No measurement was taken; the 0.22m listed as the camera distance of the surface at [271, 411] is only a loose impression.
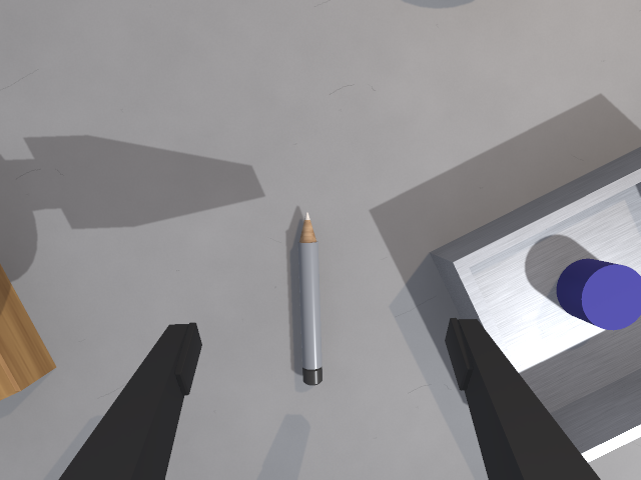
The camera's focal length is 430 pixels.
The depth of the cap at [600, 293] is 0.202m.
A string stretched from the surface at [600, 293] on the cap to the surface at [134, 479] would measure 0.203m.
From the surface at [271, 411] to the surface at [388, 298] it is 0.085m.
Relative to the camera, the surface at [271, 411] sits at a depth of 0.227m.
